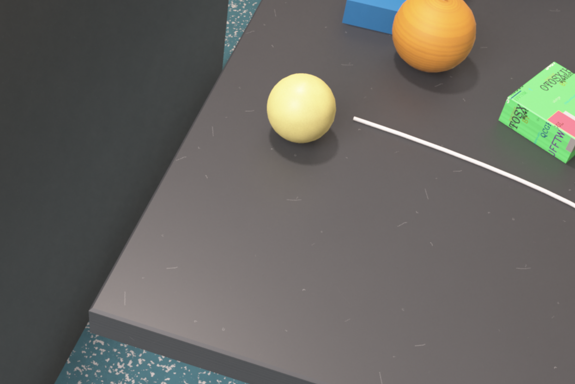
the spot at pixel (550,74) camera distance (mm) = 801
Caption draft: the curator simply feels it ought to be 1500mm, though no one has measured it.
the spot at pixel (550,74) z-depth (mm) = 801
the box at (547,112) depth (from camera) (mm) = 763
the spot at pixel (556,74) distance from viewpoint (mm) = 802
